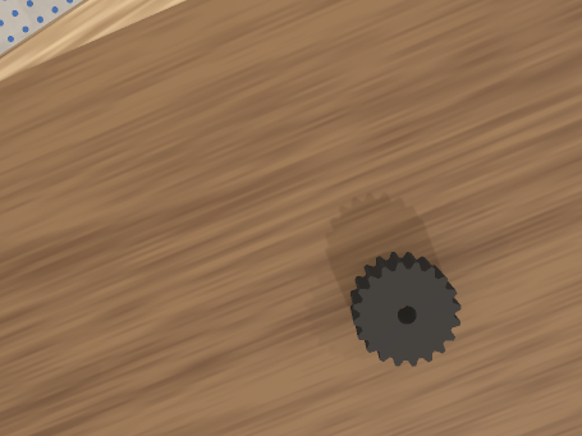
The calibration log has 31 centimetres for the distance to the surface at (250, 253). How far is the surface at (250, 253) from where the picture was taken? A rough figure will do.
31 centimetres
